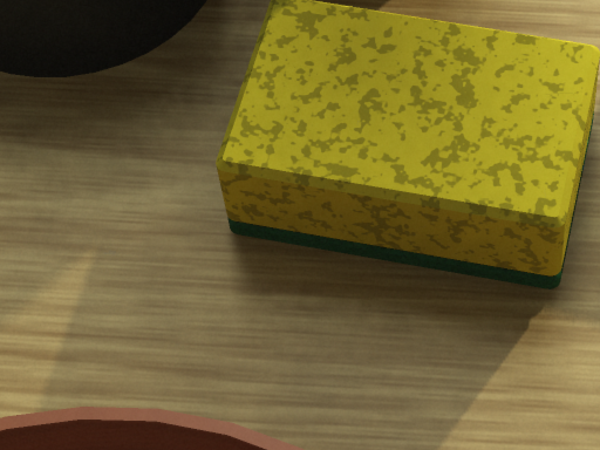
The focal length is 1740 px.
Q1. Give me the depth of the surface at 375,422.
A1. Looks like 44.7 cm.

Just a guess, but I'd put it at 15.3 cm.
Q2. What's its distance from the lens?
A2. Depth: 44.7 cm.

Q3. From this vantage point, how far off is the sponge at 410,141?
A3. It's roughly 45.2 cm from the lens.

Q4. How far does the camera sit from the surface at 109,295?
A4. Somewhere near 47.4 cm.

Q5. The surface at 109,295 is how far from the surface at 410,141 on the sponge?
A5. I'd say 9.3 cm.

